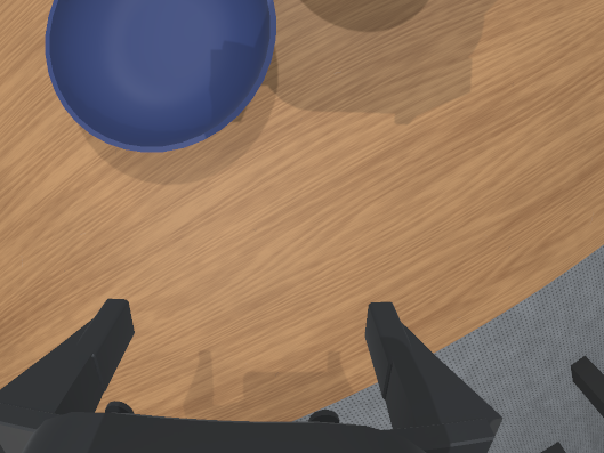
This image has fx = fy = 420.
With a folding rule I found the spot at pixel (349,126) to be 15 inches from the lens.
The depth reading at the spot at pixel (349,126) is 15 inches.
